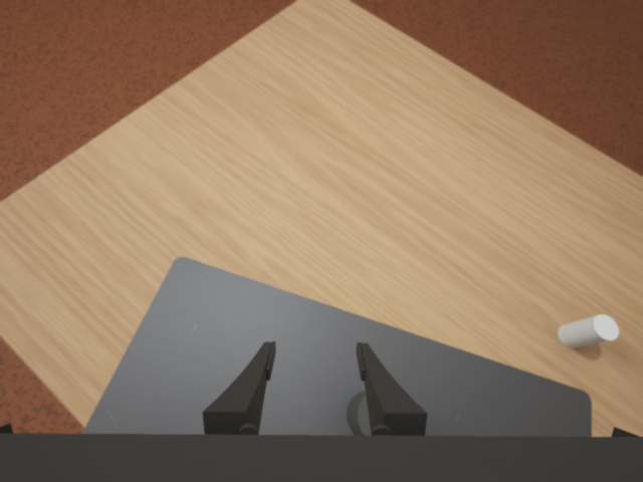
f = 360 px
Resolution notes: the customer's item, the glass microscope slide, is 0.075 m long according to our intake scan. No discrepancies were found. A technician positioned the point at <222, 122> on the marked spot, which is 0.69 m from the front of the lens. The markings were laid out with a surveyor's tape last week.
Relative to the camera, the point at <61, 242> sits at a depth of 0.567 m.
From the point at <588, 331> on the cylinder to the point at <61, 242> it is 0.799 m.
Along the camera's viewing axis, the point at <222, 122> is 0.69 m out.
